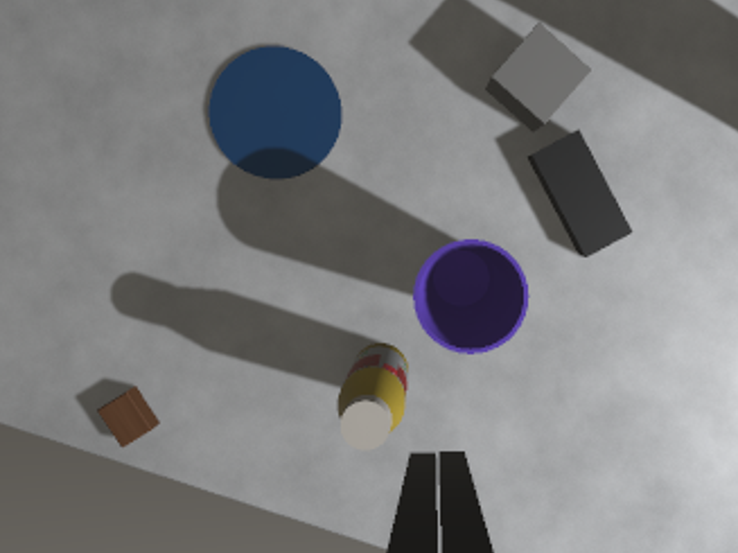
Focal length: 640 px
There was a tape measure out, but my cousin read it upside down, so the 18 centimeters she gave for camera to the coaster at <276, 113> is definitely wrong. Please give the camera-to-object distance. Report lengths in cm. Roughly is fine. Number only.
50
